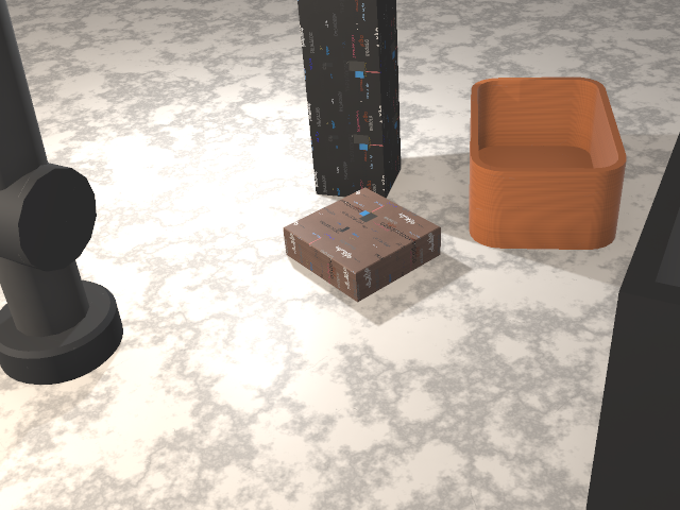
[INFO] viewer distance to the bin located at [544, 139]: 92.2 cm.
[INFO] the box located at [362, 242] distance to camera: 74.3 cm.
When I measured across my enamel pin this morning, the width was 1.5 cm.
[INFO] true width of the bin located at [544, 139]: 13.3 cm.
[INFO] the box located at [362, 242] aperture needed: 10.8 cm.
